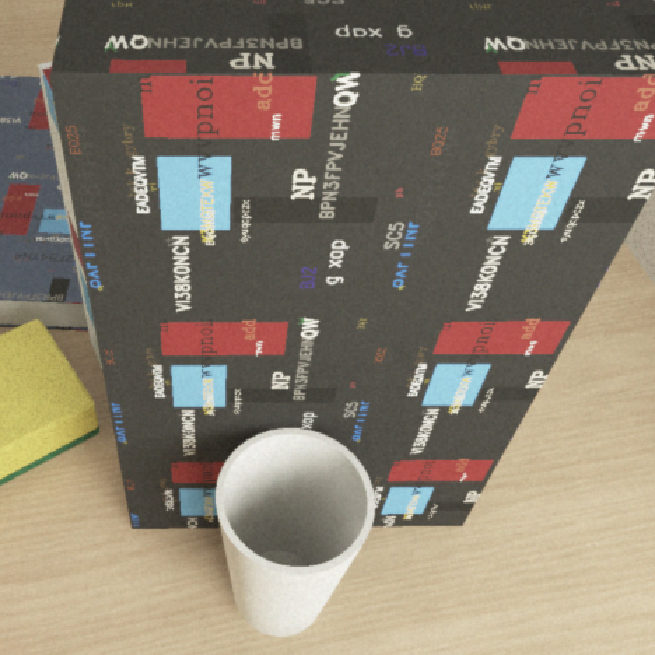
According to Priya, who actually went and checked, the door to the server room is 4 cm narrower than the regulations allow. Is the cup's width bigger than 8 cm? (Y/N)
N
